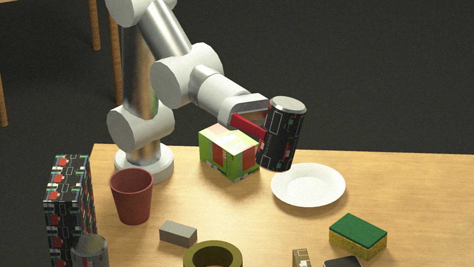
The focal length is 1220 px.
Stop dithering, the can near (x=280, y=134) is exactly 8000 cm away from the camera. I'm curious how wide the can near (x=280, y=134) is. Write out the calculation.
8000 cm can't be right, so I'll go by the picture.
Distance ≈ 211.9 cm
Edges: (265, 130), (298, 139)
Apparent size = √((298 - 265)² + (139 - 130)²) = 34 px
Real size = distance × apparent size / focal length = 211.9 × 34 / 1220 = 5.9 cm
